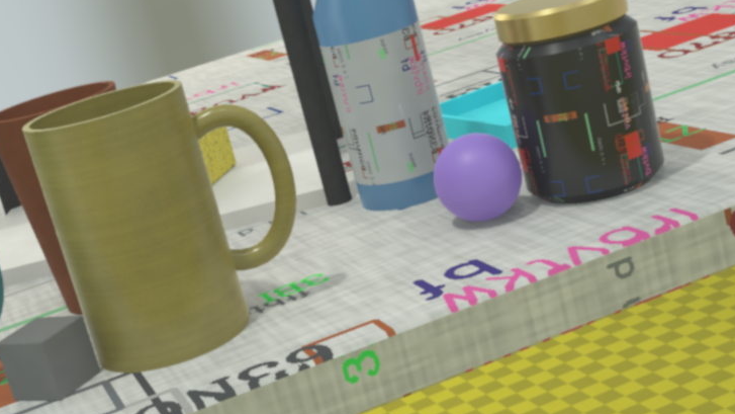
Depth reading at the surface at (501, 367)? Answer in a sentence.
Along the camera's viewing axis, the surface at (501, 367) is 2509 millimeters out.
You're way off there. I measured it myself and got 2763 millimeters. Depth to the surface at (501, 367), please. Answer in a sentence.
Seen from the camera, the surface at (501, 367) lies at a depth of 2763 millimeters.
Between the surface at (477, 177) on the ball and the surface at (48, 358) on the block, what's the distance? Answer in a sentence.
Measured point to point, the surface at (477, 177) on the ball and the surface at (48, 358) on the block are 238 millimeters apart.
